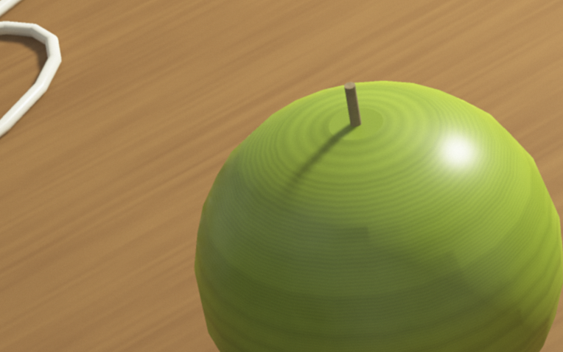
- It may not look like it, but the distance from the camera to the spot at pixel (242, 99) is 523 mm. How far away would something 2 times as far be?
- 1046 mm
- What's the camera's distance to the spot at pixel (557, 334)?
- around 440 mm
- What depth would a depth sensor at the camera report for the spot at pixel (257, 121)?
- around 515 mm
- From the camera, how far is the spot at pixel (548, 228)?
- around 402 mm
